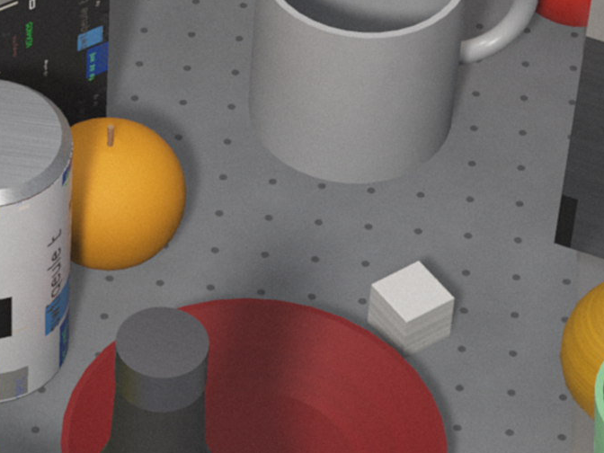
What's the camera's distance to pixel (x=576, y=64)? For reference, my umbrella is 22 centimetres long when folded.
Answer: 167 centimetres
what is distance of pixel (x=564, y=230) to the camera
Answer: 159 centimetres
